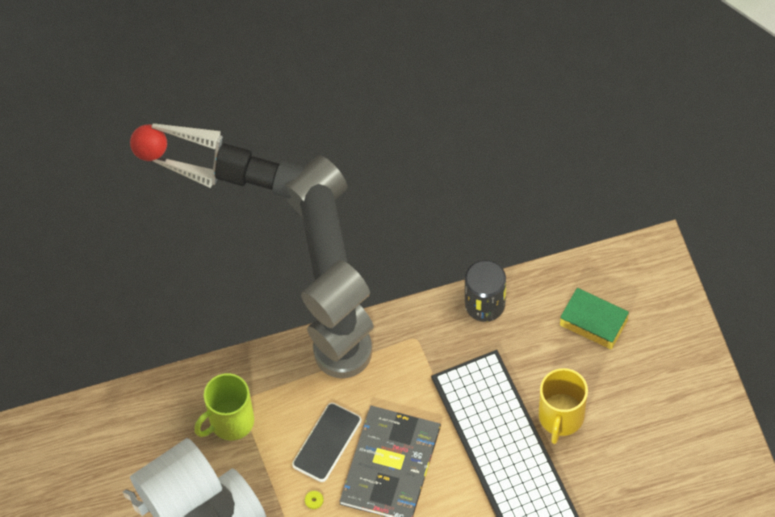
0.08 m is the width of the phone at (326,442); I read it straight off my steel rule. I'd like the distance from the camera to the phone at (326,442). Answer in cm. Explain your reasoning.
Actual size = 8.0 cm (from the question)
Opposite edges: (311, 432), (343, 452)
Size in pixels = sqrt((343 - 311)^2 + (452 - 432)^2) = 38 px
Focal length: about 2380 px
Distance = focal length * actual size / size in pixels = 2380 * 8.0 / 38 = 501.1 cm
